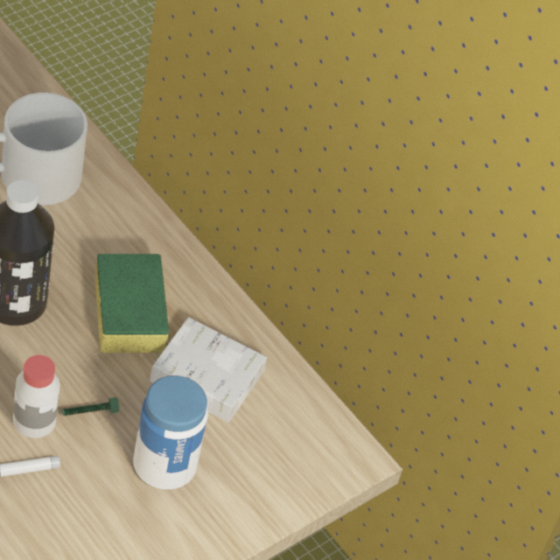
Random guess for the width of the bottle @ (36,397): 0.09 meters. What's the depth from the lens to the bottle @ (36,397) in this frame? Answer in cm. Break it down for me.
Physical size ≈ 4.2 cm
Opposite edges: (15, 394), (58, 397)
Size in the image = sqrt((58 - 15)^2 + (397 - 394)^2) = 43 px
Focal length ≈ 2020 px
Depth = focal length * physical size / size in the image = 2020 * 4.2 / 43 = 197.3 cm
